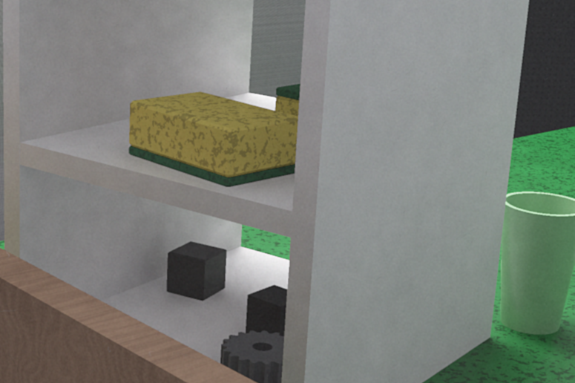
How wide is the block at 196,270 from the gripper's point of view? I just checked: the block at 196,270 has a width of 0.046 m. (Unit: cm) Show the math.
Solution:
Actual size = 4.6 cm (from the question)
Answer: 4.6 cm
